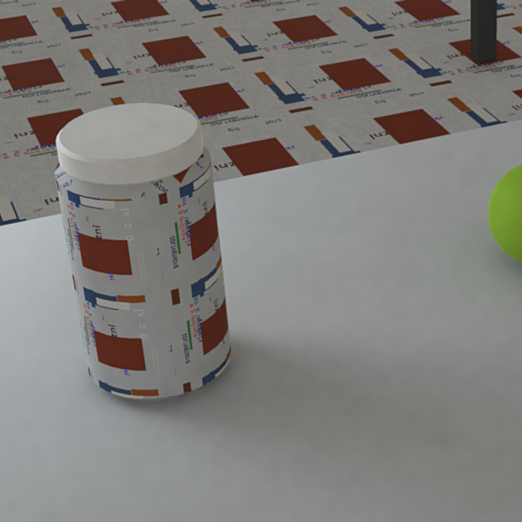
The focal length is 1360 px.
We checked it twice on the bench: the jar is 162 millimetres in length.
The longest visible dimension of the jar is 162 millimetres.
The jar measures 79 millimetres across.
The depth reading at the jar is 704 millimetres.
